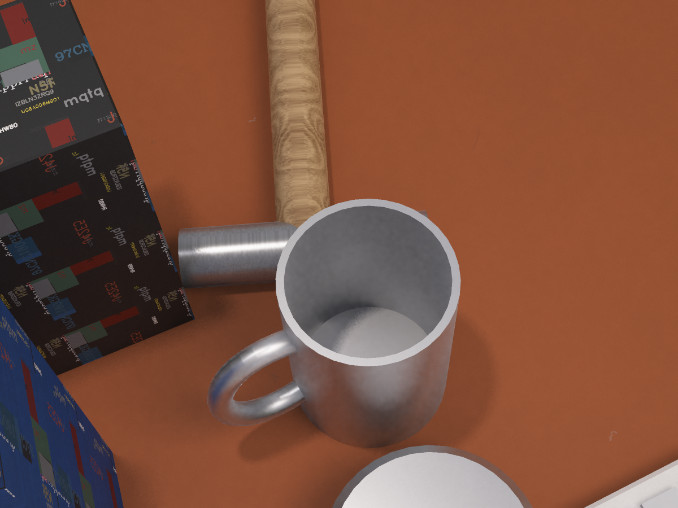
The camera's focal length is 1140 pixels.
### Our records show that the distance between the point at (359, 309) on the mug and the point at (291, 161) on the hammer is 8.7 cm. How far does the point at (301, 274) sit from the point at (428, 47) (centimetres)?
about 21.3 cm

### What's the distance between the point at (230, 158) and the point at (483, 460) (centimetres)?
about 23 cm

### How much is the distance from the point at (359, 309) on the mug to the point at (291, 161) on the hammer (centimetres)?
8.7 cm

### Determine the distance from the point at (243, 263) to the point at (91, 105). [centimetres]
about 16.8 cm

